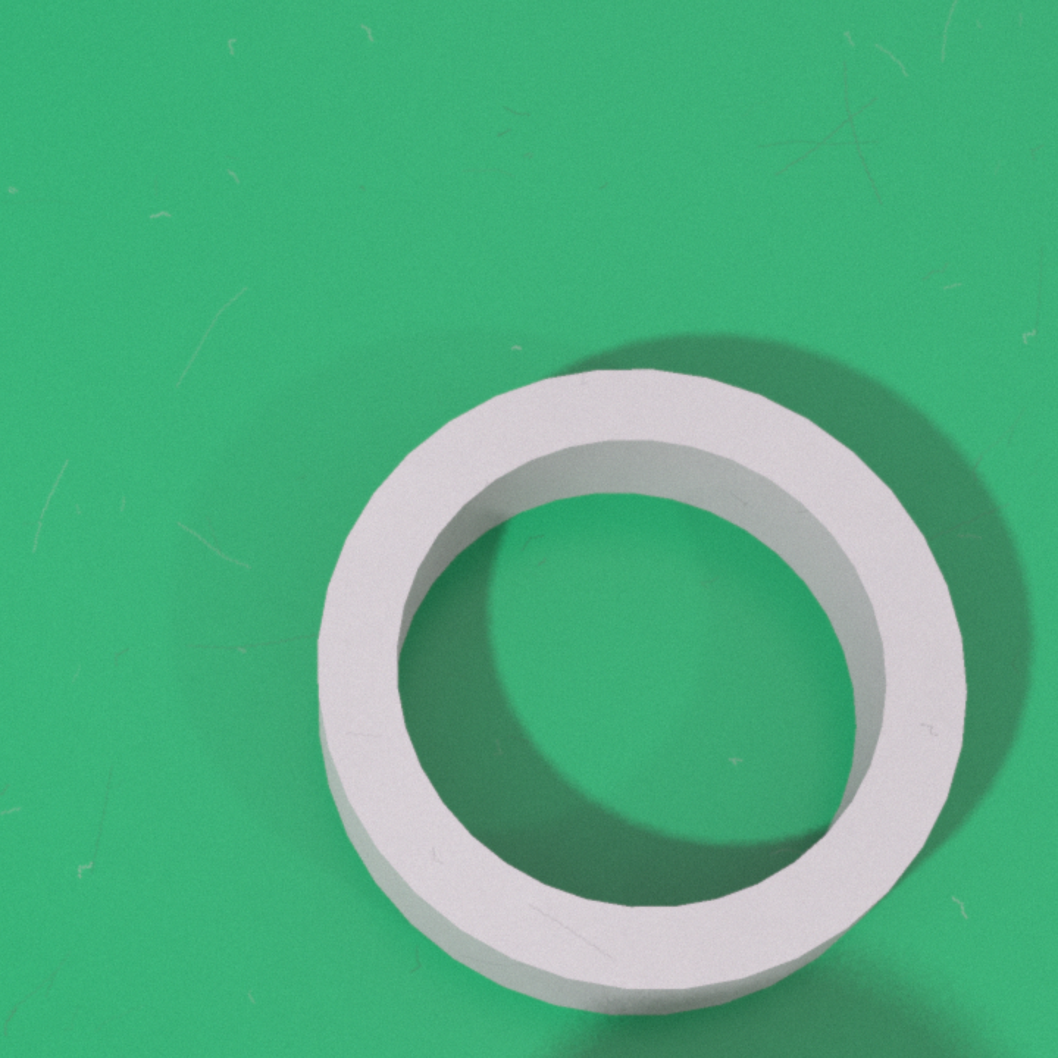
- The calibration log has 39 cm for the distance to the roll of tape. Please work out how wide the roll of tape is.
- 9.5 cm
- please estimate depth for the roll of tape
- 39 cm
